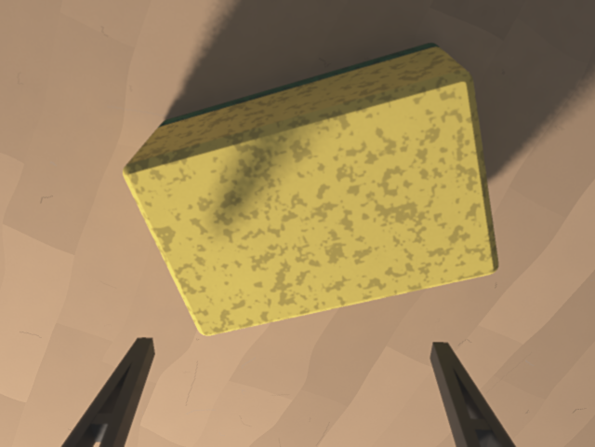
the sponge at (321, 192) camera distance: 13 centimeters
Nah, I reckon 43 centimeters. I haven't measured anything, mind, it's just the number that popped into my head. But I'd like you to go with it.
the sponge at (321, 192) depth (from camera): 13 centimeters
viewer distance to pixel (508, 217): 17 centimeters
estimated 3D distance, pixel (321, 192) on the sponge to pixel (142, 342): 6 centimeters
